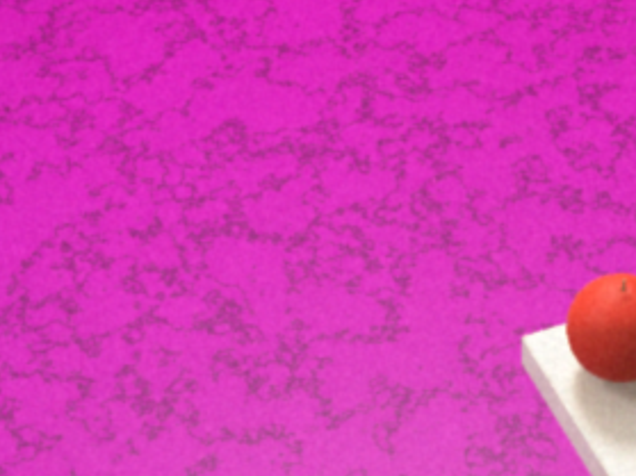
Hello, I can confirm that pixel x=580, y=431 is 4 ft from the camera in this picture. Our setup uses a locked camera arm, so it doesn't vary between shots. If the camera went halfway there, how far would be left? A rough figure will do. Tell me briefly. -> That comes to 2 ft.
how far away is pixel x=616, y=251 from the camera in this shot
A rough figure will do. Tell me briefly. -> That's 7 ft.
